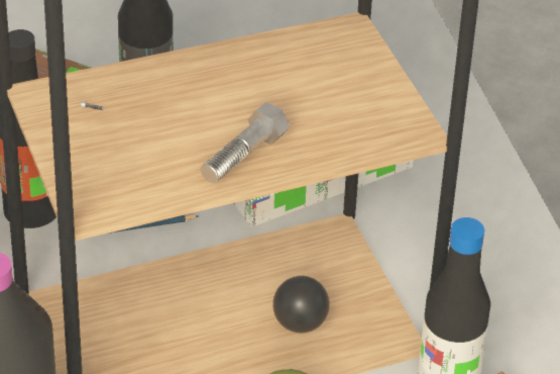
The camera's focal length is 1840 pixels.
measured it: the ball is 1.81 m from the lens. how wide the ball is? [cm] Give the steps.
Depth ~ 181.0 cm, as given
Edges: (272, 304), (329, 304)
Apparent span = 329 - 272 = 57 px
Physical span = depth * apparent span / focal length = 181.0 * 57 / 1840 = 5.6 cm
